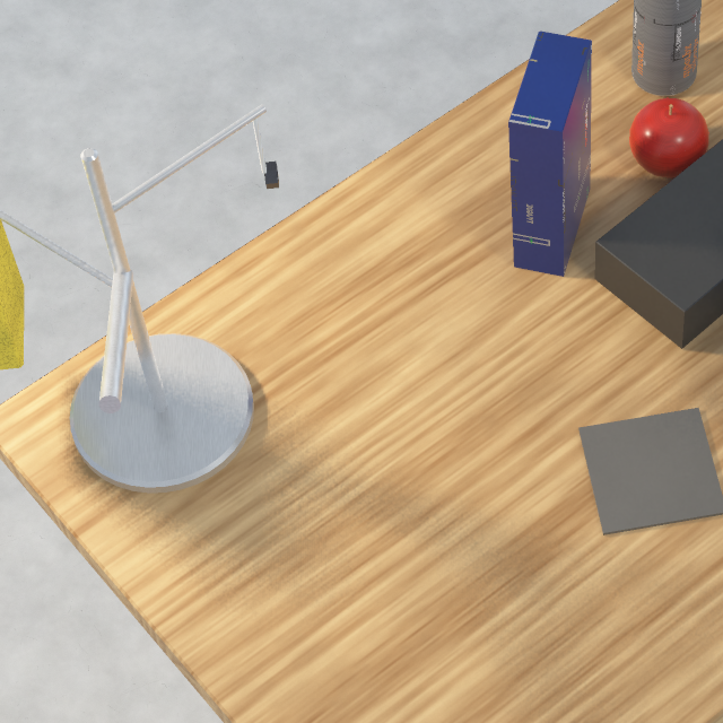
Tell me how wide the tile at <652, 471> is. about 9 centimetres
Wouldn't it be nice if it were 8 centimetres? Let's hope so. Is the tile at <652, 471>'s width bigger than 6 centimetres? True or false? true
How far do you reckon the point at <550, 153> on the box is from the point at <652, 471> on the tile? about 24 centimetres
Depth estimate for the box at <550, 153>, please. about 160 centimetres
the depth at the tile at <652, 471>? about 162 centimetres
